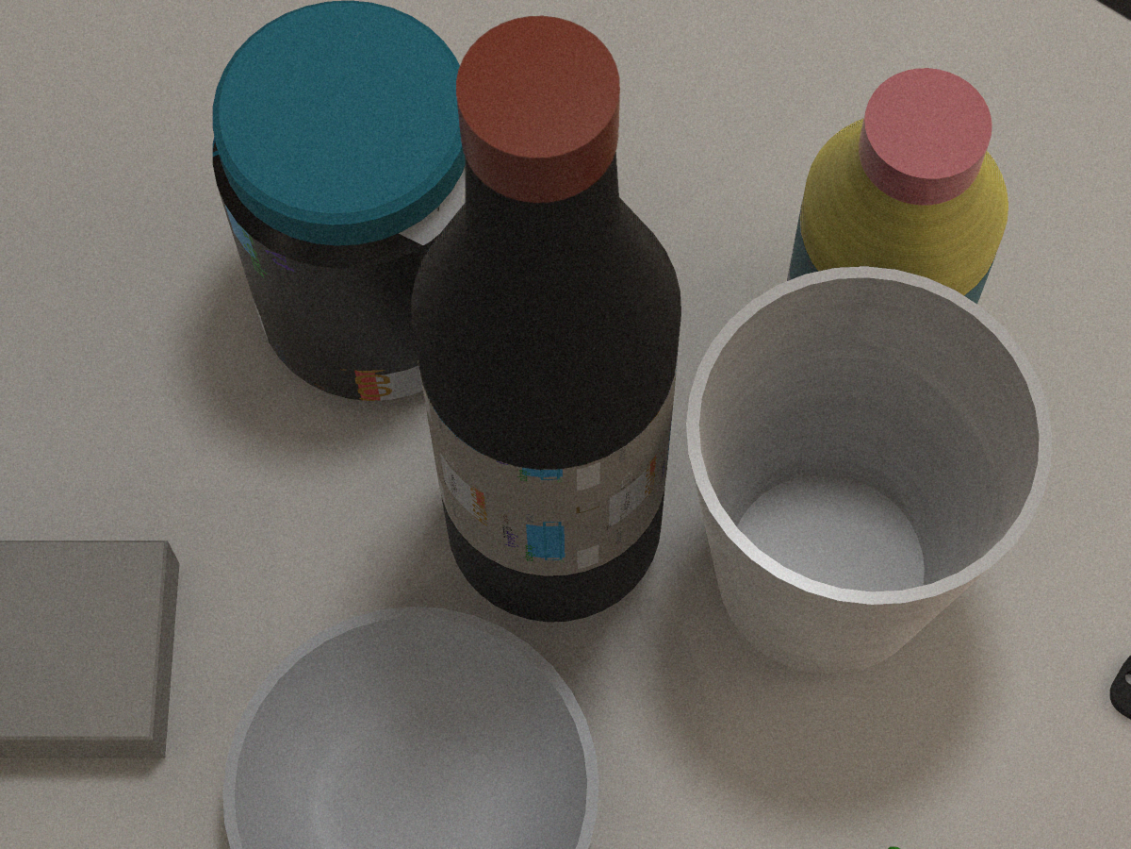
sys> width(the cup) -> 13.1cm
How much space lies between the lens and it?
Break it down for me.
Physical size = 13.1 cm (your figure)
Edge pixels: (715, 573), (996, 321)
Size in pixels = sqrt((996 - 715)^2 + (573 - 321)^2) = 377 px
Focal length ≈ 2200 px
Distance from the camera = focal length * physical size / size in pixels = 2200 * 13.1 / 377 = 76.4 cm
